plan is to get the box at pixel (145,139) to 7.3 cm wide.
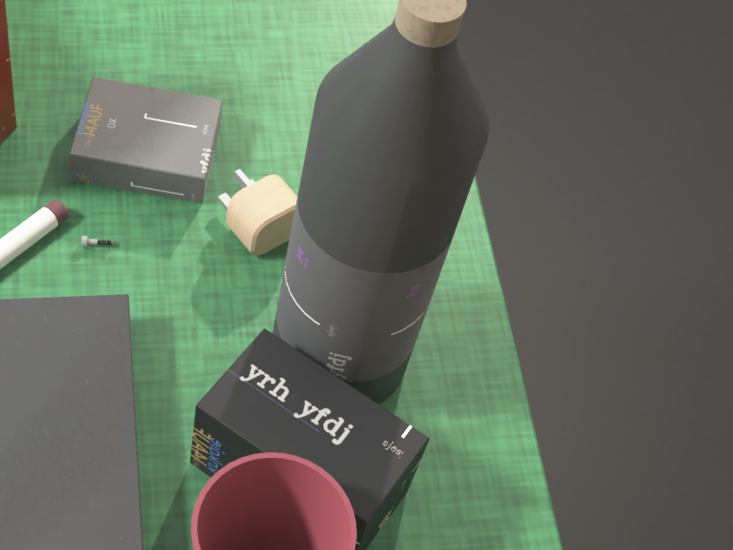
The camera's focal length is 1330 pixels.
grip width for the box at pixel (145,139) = 9.2 cm
